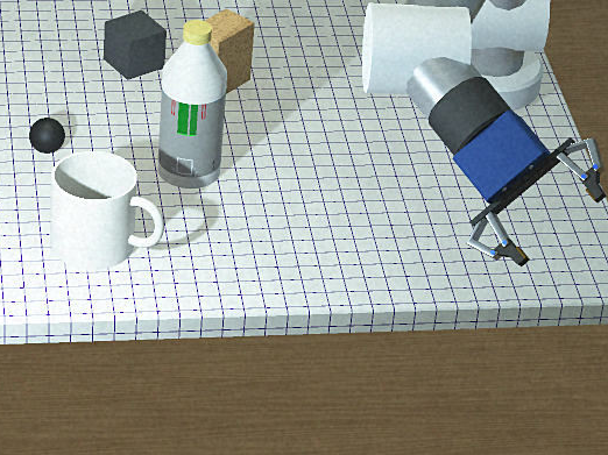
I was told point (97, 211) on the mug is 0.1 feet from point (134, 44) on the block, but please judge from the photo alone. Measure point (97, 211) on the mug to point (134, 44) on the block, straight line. 1.2 feet
